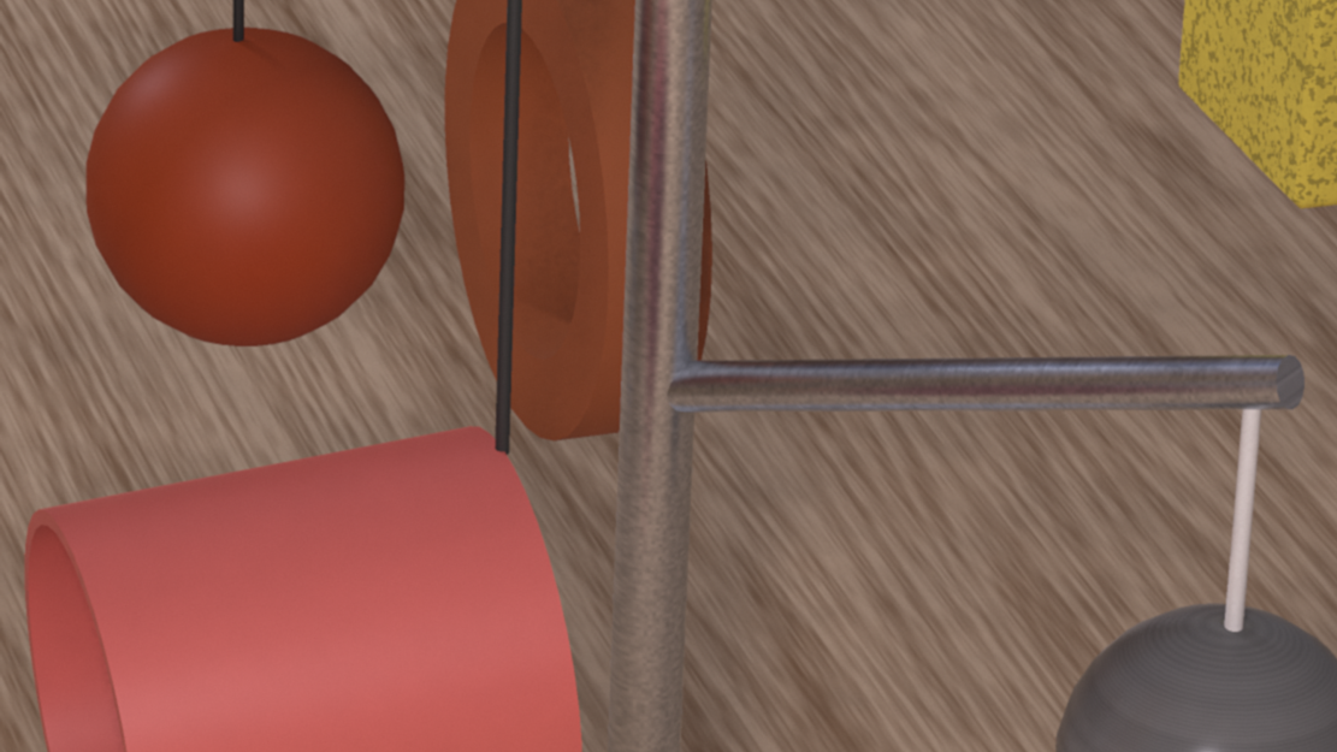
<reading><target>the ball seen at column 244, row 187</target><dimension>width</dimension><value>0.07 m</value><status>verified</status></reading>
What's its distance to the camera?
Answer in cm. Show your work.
Physical span = 7.0 cm (given)
Edges: (86, 187), (403, 187)
Span in pixels = 403 - 86 = 317 px
Focal length ≈ 6380 px
Distance from the camera = focal length · physical span / span in pixels = 6380 · 7.0 / 317 = 140.9 cm
